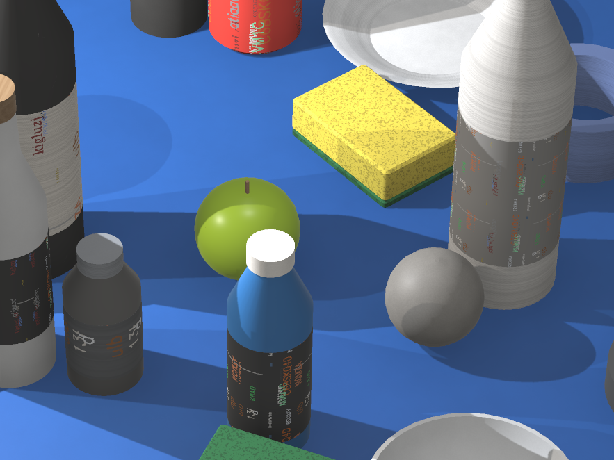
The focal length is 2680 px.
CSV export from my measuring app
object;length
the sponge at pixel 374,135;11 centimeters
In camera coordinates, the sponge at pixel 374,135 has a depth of 187 centimeters.
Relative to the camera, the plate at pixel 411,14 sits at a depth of 203 centimeters.
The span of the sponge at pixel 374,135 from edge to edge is 7 centimeters.
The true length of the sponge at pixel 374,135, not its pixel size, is 11 centimeters.
